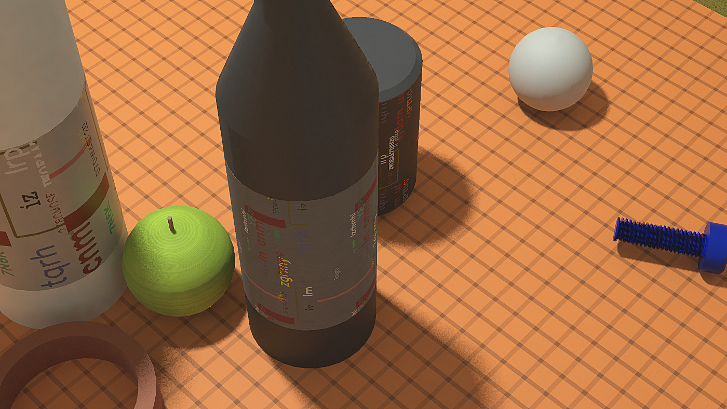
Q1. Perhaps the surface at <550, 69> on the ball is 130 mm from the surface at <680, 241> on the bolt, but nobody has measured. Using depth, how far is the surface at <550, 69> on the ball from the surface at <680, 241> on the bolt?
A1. roughly 142 mm

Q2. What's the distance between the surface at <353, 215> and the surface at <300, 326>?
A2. roughly 89 mm

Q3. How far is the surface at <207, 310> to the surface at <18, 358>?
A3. roughly 111 mm

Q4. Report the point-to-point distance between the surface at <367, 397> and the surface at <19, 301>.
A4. roughly 205 mm

